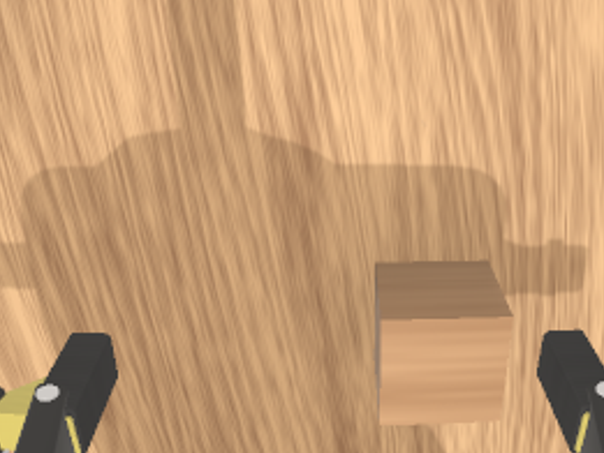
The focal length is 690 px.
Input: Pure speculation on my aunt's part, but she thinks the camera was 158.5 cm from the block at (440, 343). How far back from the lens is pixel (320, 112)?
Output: 16.9 cm
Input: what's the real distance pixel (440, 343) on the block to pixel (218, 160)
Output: 7.2 cm
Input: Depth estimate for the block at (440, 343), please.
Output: 15.7 cm
